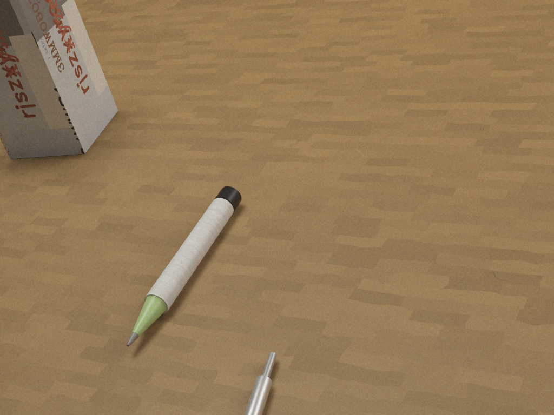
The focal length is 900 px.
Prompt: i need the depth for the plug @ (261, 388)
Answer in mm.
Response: Somewhere near 419 millimetres.

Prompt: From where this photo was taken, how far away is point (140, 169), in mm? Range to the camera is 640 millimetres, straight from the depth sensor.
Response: The answer is 640 millimetres.

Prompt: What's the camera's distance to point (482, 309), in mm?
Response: 438 millimetres from the camera.

